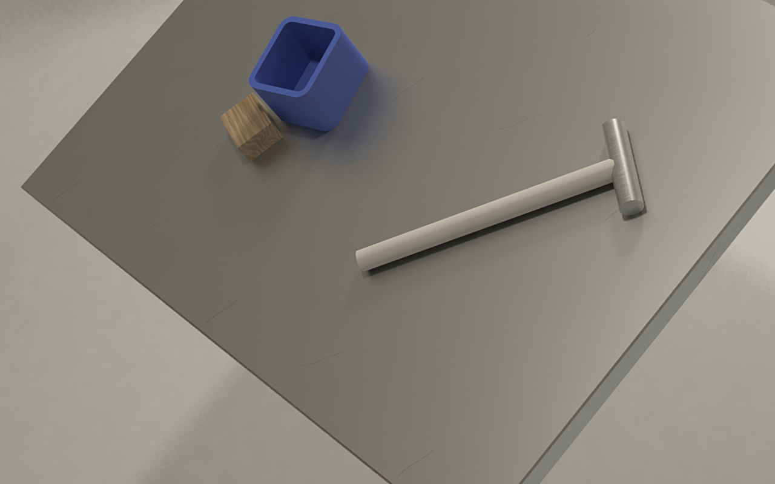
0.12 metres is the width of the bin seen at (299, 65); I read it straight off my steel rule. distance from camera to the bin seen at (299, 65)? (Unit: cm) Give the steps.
Real size = 12.0 cm, as given
Edges: (265, 47), (352, 97)
Size in pixels = √((352 − 265)² + (97 − 47)²) = 100 px
Focal length ≈ 1710 px
Depth = focal length × real size ÷ size in pixels = 1710 × 12.0 ÷ 100 = 205.2 cm
